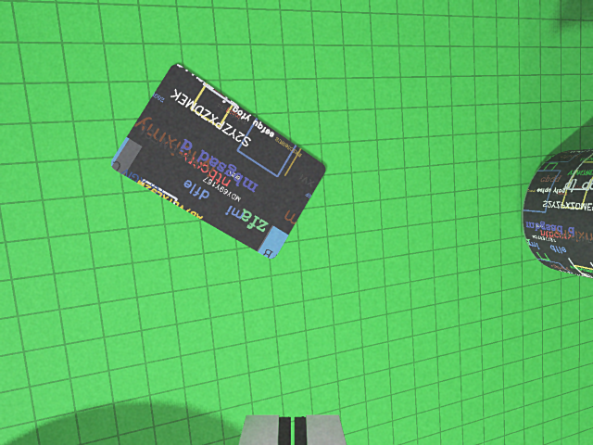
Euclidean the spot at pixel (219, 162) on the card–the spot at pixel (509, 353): 21 centimeters
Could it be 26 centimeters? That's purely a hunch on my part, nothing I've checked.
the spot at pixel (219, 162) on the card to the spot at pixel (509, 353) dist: 21 centimeters
